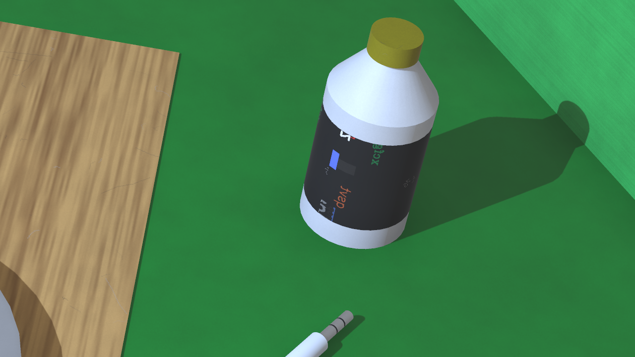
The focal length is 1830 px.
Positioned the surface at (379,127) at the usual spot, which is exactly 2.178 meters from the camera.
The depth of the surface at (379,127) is 2.178 meters.
